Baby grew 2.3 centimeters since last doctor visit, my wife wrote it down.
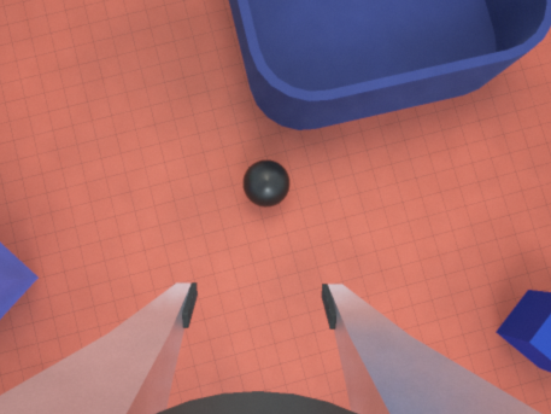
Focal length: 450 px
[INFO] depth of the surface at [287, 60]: 27 centimeters
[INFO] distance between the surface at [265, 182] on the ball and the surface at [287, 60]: 8 centimeters
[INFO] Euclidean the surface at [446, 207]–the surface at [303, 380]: 13 centimeters
